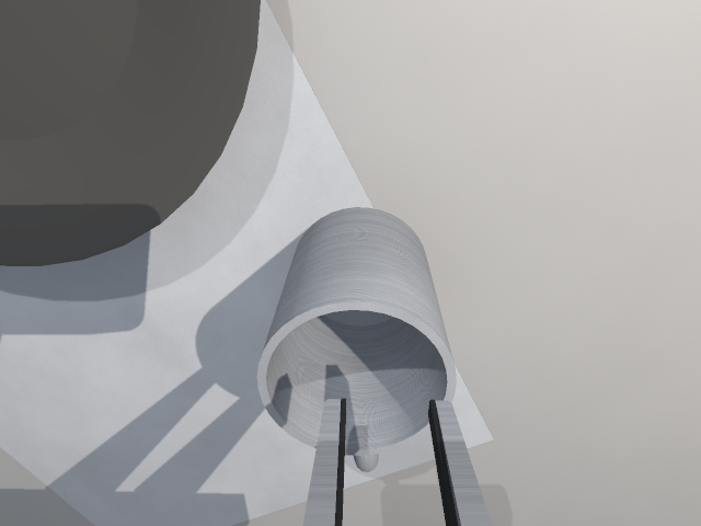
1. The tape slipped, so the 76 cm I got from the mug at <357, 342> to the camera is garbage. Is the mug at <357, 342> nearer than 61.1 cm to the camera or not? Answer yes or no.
yes
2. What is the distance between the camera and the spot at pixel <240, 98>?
Approximately 16.5 cm.
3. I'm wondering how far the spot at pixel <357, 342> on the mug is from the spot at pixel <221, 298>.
Around 7.3 cm, point to point.
